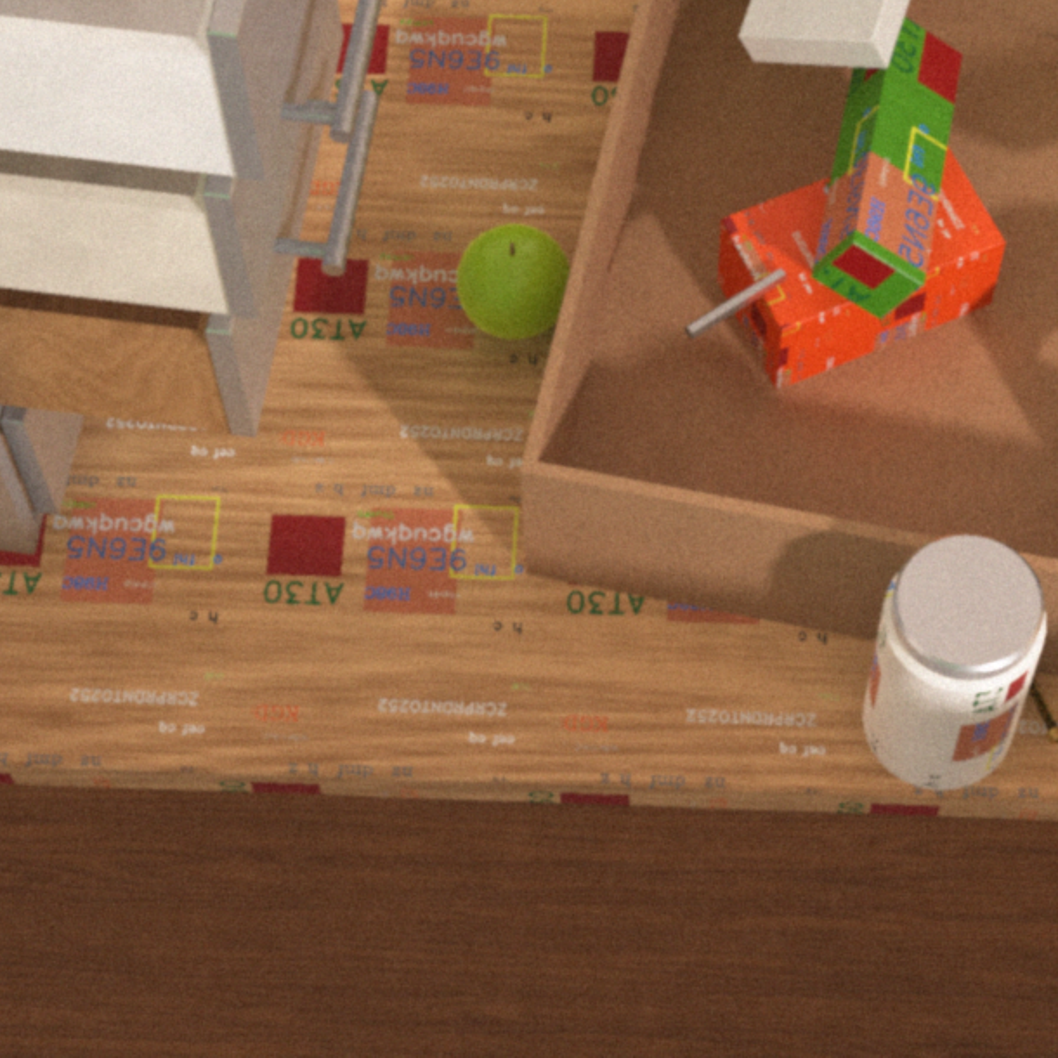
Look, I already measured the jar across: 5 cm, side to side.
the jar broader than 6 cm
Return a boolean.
False
